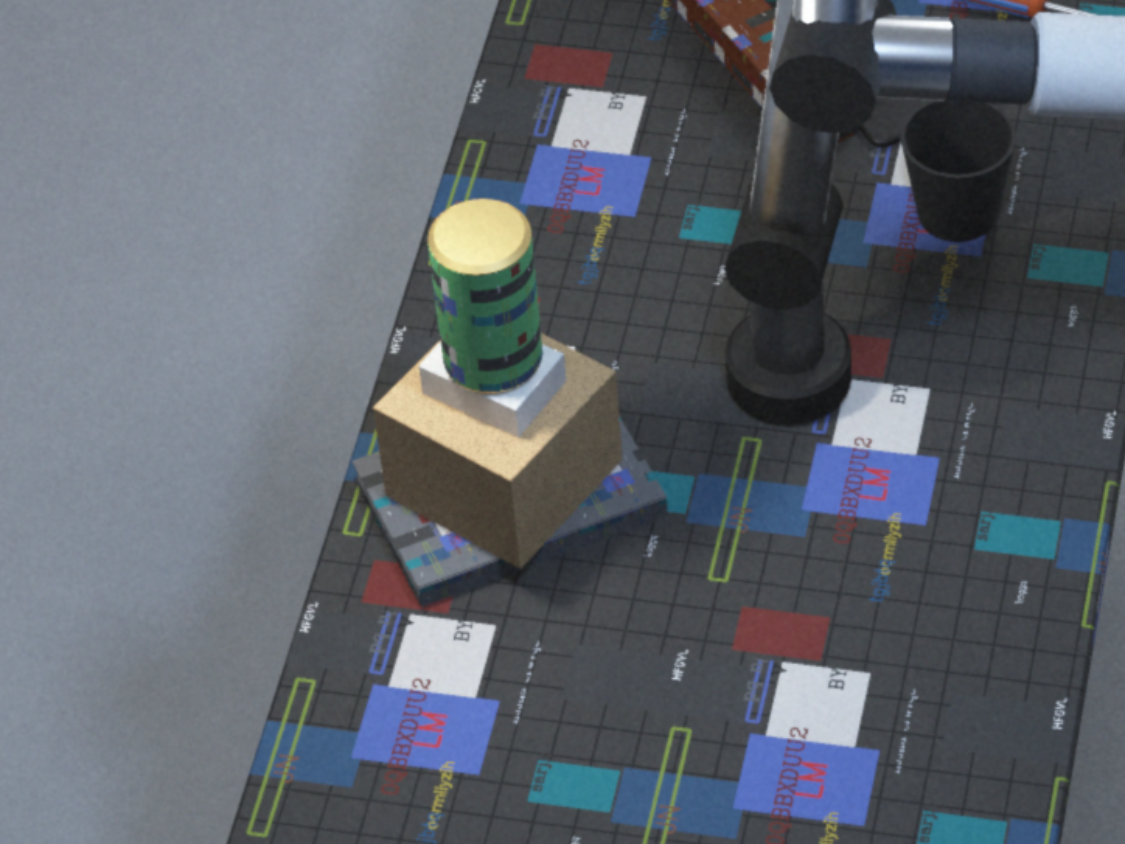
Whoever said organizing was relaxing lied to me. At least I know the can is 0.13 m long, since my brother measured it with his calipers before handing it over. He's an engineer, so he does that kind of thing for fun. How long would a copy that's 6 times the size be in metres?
Going by the figure you gave, it's 0.78 m.

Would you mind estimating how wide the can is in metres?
0.06 m

